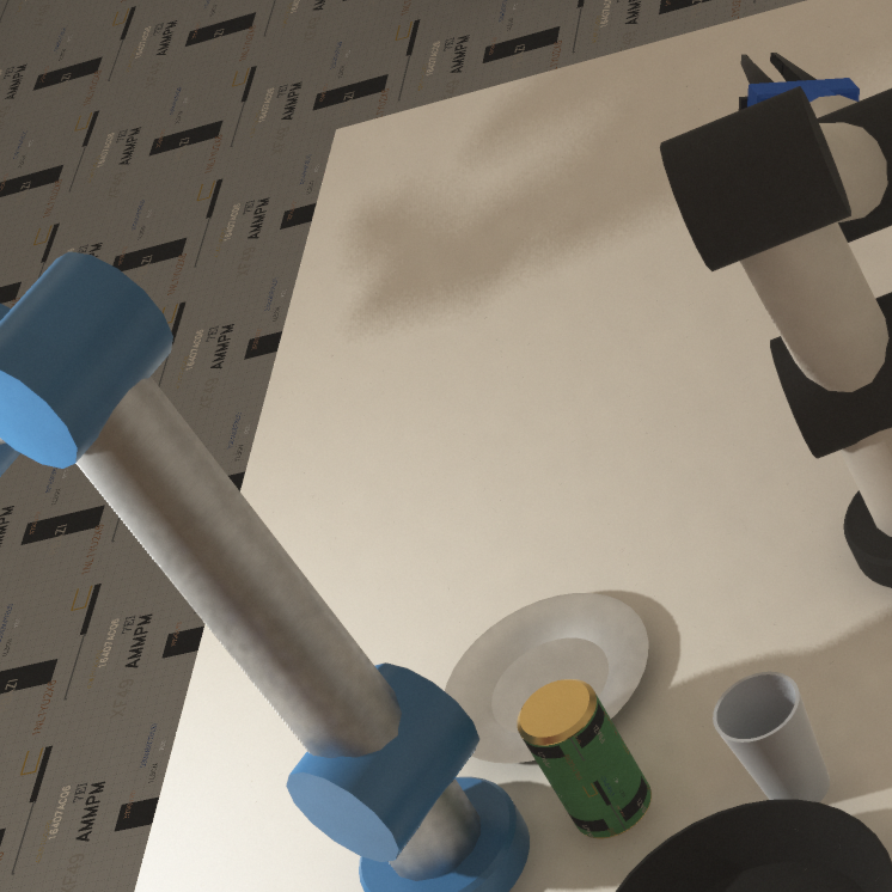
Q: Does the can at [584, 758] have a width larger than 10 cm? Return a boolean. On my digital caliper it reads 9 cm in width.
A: False
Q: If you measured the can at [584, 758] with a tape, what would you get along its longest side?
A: 18 cm.
